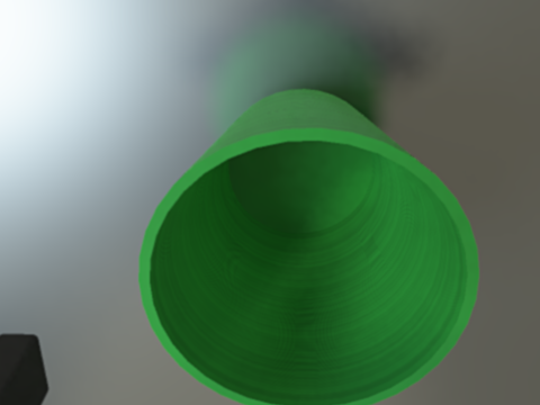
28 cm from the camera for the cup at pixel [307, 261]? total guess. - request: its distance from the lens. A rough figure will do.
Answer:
23 cm
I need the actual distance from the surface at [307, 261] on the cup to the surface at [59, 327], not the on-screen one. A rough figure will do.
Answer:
13 cm
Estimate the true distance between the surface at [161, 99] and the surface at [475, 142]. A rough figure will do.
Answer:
12 cm
